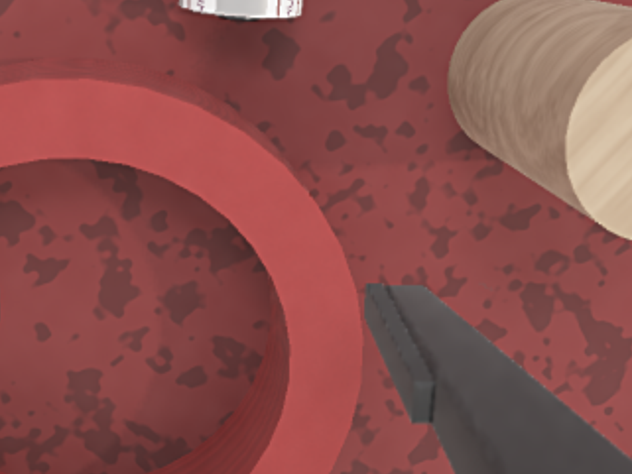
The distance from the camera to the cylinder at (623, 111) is 139 millimeters.
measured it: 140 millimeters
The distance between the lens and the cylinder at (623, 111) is 140 millimeters.
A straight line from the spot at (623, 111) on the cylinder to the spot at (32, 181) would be 104 millimeters long.
